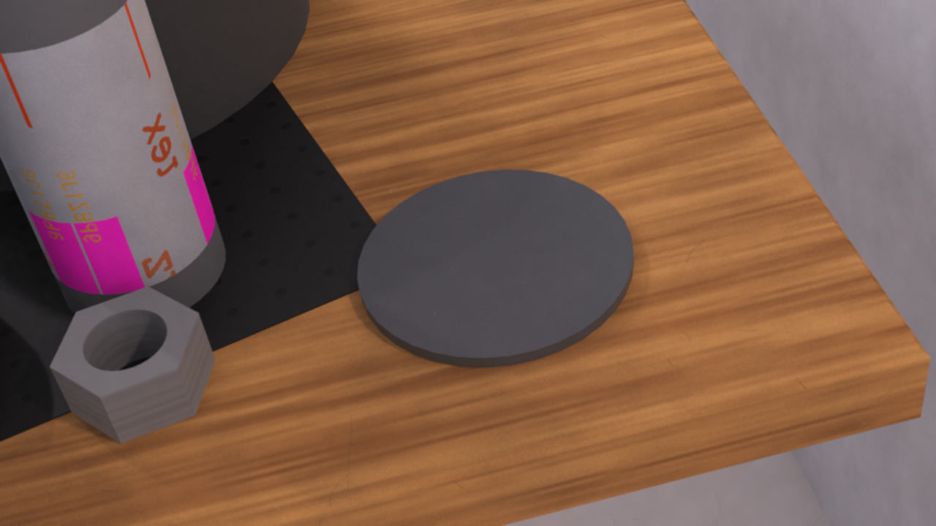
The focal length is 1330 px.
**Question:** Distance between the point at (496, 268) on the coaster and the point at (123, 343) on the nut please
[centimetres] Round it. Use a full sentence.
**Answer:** The point at (496, 268) on the coaster and the point at (123, 343) on the nut are 12 cm apart.

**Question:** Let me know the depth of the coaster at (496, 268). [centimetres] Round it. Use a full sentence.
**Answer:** In camera coordinates, the coaster at (496, 268) has a depth of 41 cm.

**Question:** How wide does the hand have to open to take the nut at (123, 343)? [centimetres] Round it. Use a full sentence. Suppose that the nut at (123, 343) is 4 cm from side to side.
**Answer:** For the nut at (123, 343), the width is 4 cm.

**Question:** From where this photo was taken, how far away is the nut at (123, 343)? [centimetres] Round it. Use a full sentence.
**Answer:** The depth of the nut at (123, 343) is 37 cm.

